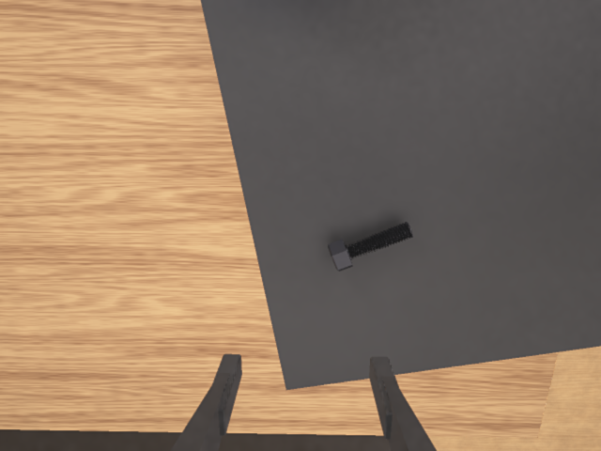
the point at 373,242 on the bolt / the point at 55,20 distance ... 9.5 in
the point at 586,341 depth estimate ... 10.5 in
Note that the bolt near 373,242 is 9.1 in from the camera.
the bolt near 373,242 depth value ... 9.1 in
